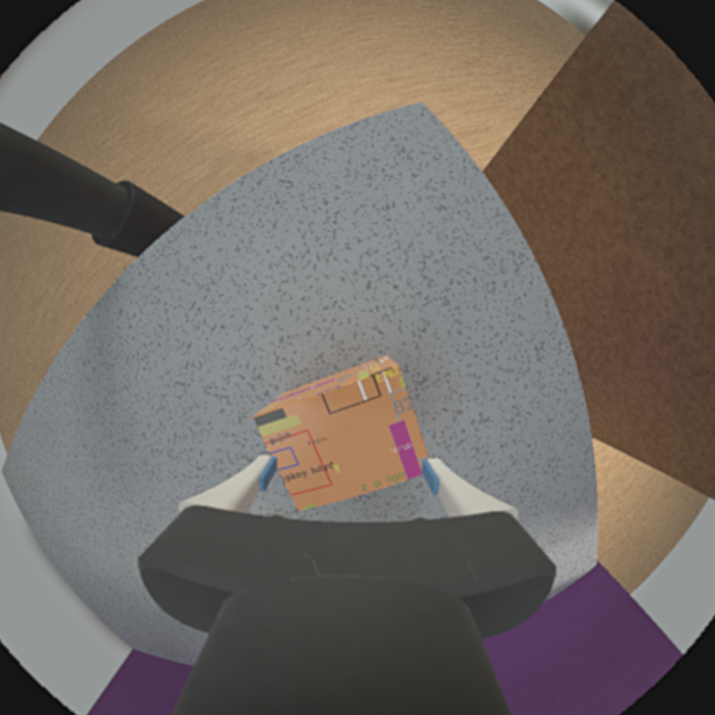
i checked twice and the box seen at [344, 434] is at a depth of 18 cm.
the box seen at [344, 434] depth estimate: 18 cm
